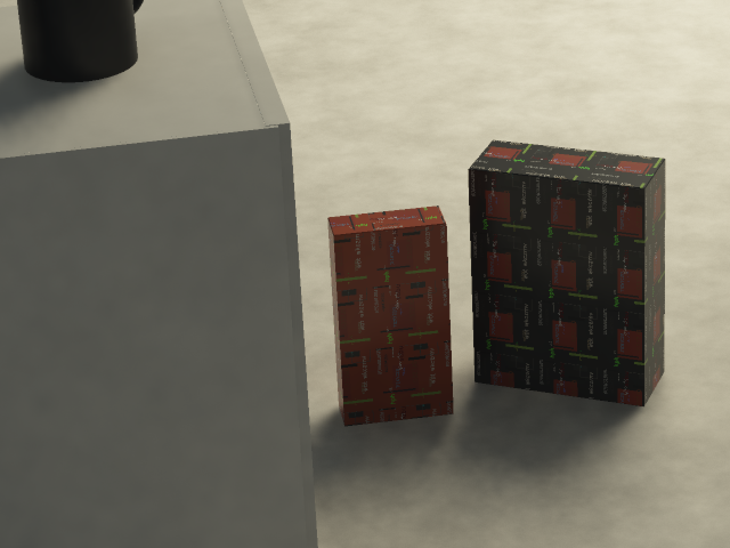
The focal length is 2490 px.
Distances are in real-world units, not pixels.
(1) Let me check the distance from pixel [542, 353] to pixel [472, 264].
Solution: 0.1 m
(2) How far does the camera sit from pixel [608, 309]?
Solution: 2.16 m
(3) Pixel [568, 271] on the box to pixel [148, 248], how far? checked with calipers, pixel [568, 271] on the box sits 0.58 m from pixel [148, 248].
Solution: 0.58 m
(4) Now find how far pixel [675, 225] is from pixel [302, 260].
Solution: 0.38 m
